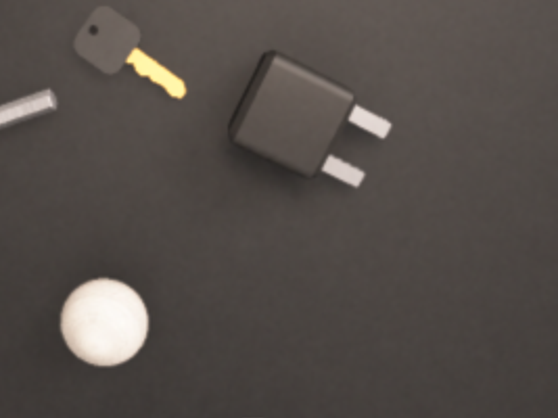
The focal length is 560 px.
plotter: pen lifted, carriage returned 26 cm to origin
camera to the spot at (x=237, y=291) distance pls 24.9 cm
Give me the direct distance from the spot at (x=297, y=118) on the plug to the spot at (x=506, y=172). 10.6 cm
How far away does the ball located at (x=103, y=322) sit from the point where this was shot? 21.1 cm
